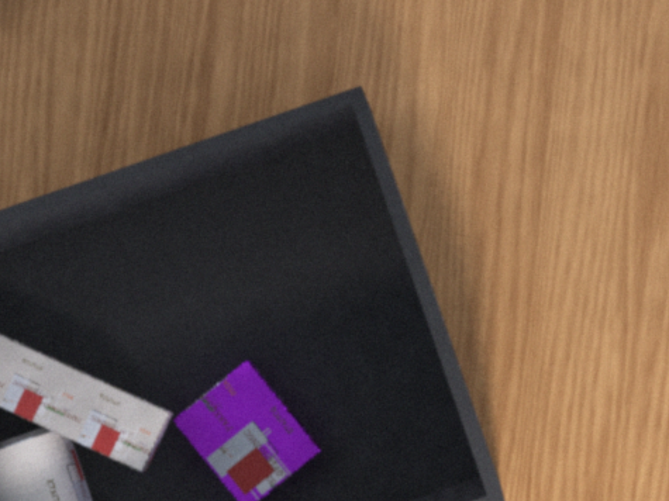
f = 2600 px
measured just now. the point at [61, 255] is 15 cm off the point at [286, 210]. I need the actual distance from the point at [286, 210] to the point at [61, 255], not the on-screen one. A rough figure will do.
15 cm
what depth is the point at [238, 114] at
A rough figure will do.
approximately 171 cm
